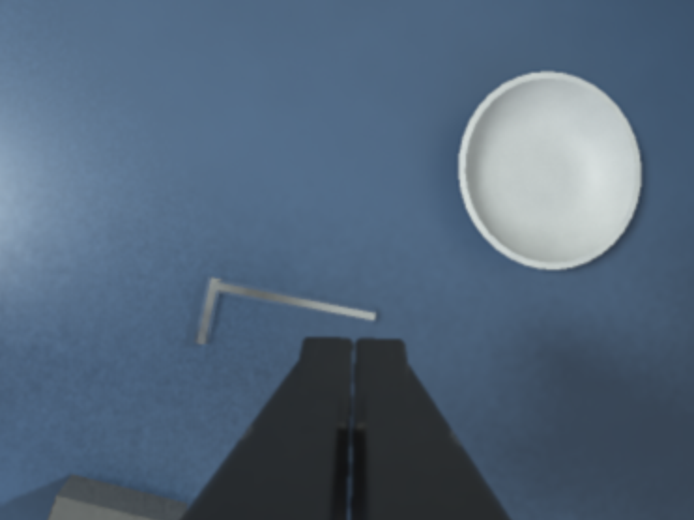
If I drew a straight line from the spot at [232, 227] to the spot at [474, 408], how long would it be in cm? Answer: Somewhere around 14.5 cm.
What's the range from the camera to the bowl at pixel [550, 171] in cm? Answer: 30.9 cm.
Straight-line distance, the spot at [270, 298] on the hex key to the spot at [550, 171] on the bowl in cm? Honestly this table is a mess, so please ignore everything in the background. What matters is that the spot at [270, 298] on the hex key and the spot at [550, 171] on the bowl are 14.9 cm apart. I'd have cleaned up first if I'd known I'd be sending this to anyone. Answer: I get 14.9 cm.
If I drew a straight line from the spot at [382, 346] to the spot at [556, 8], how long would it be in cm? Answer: Straight line: 25.5 cm.
